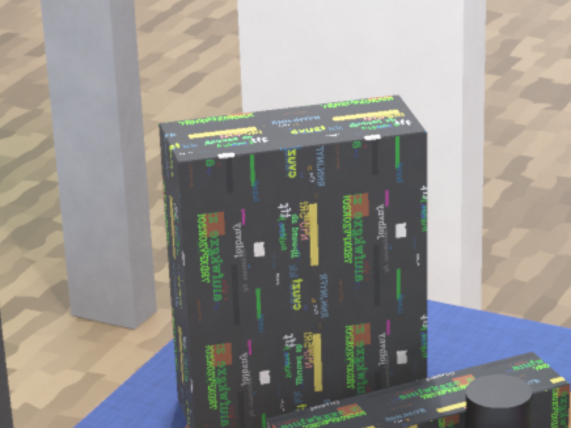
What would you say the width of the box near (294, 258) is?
0.5 feet.

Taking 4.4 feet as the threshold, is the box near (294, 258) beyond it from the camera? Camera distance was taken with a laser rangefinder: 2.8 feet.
No.

